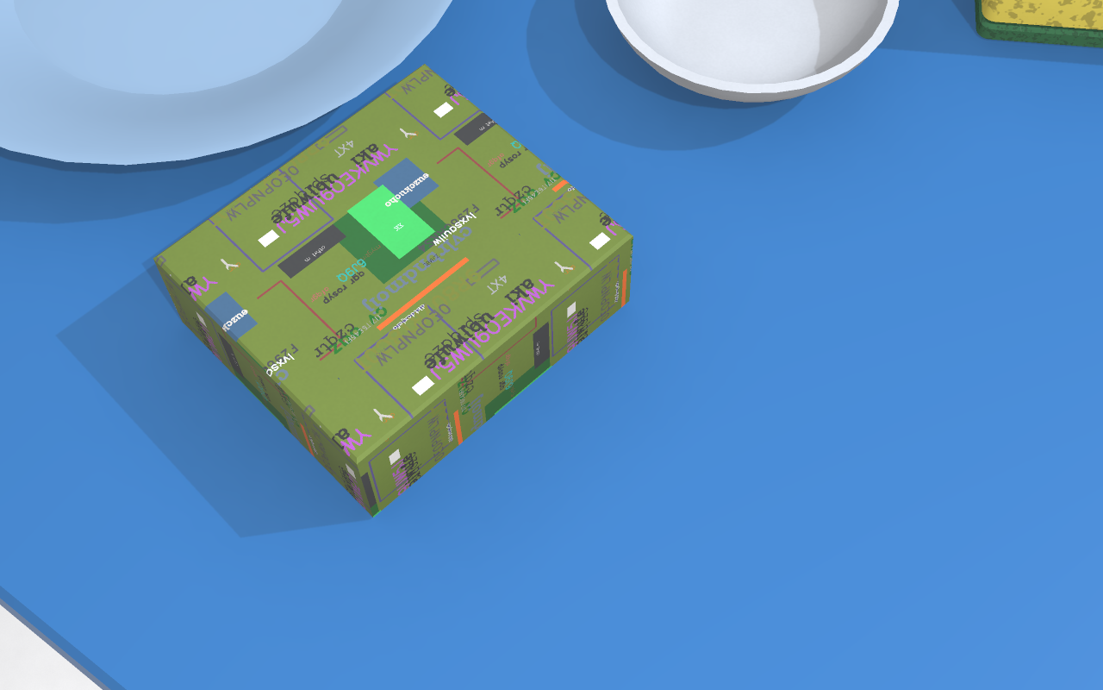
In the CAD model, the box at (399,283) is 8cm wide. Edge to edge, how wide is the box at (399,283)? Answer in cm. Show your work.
Physical size = 8.0 cm, as given
So the width is 8.0 cm.
